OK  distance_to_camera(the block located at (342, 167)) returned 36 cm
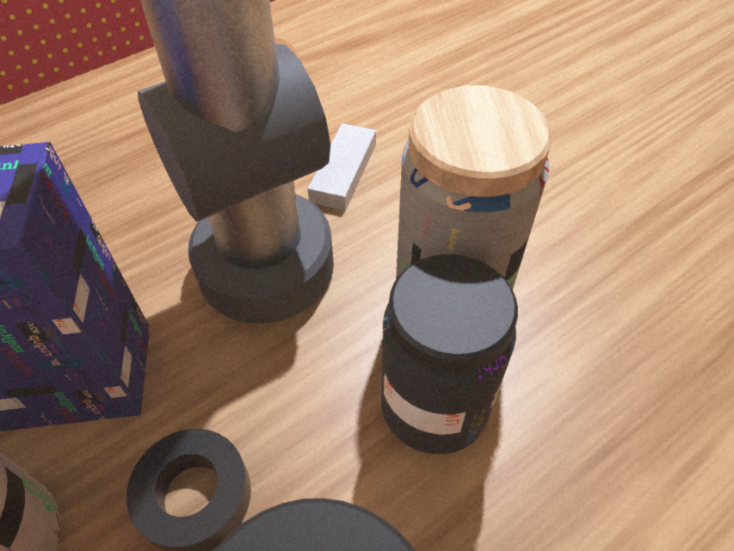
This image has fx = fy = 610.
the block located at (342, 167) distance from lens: 36 cm
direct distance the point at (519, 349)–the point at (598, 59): 26 cm
